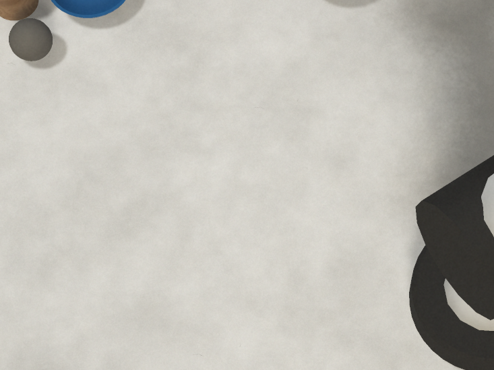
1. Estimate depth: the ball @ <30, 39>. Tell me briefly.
About 1.068 m from the camera.
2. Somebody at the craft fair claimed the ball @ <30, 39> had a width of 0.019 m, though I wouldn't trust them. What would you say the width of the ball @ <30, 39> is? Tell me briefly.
Approximately 0.039 m.
